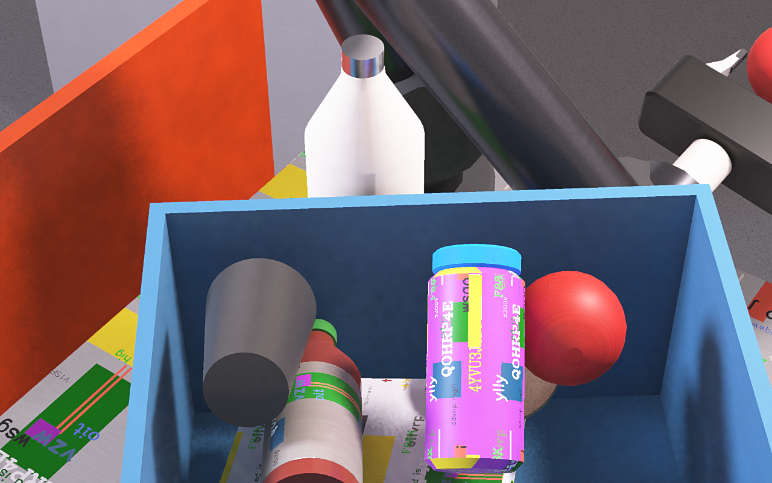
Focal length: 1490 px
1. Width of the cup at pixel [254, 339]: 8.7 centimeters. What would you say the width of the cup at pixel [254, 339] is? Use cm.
8.7 centimetres
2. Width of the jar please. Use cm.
8.1 centimetres
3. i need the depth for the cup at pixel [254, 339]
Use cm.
120.7 centimetres
